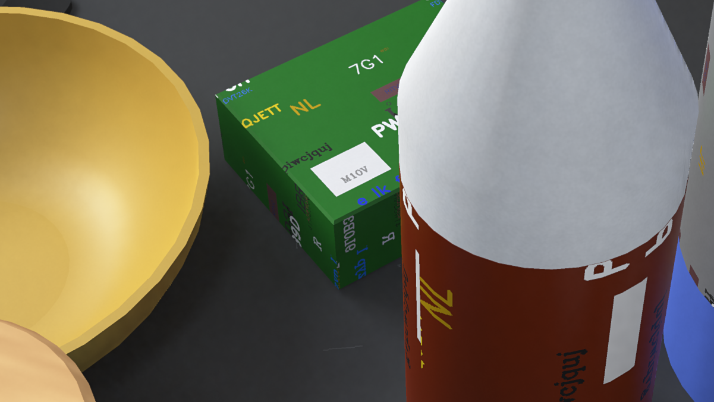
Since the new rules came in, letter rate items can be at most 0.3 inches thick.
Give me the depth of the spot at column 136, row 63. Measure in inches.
approx. 18 inches

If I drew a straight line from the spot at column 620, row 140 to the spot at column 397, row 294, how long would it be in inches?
approx. 6.6 inches

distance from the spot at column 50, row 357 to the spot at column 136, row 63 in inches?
approx. 7.5 inches

